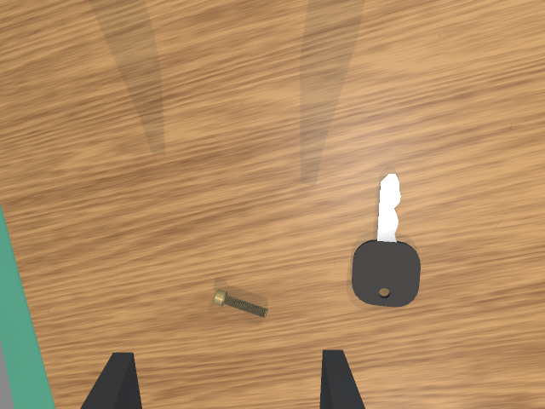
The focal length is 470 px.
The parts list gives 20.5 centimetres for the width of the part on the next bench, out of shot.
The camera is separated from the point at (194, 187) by 18.5 centimetres.
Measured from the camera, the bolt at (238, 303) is 18.3 centimetres away.
